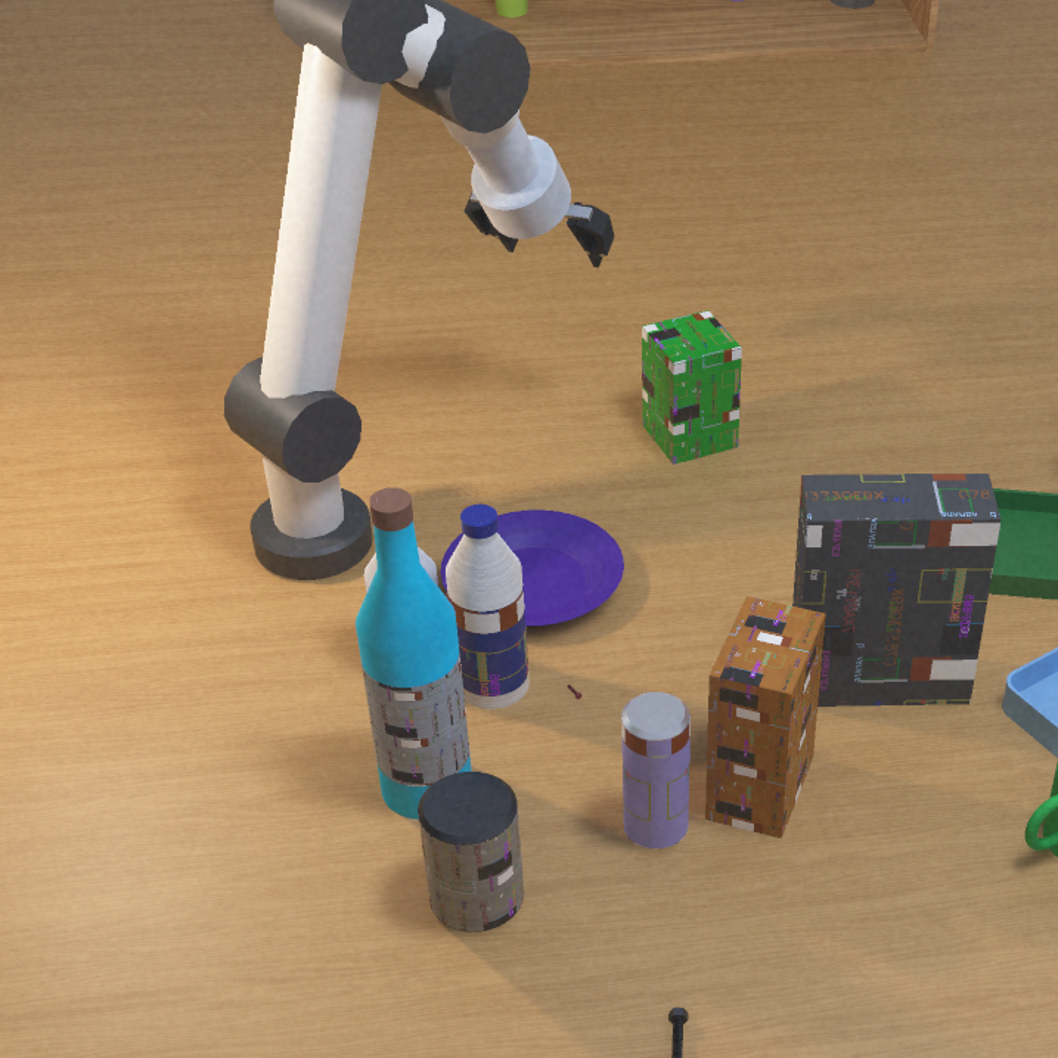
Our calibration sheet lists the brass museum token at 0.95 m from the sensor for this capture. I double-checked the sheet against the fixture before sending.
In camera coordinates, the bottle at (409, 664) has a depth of 1.32 m.
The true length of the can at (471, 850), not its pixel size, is 0.13 m.
